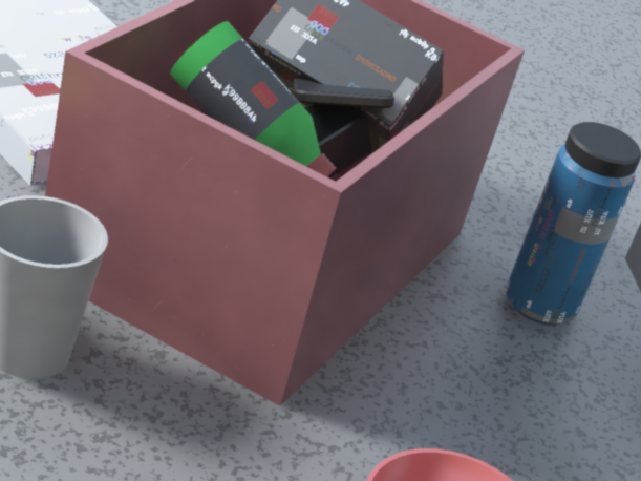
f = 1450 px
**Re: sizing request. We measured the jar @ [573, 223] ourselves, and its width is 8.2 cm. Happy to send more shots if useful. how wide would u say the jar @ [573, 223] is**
8.2 cm

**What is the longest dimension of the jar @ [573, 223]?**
21.7 cm

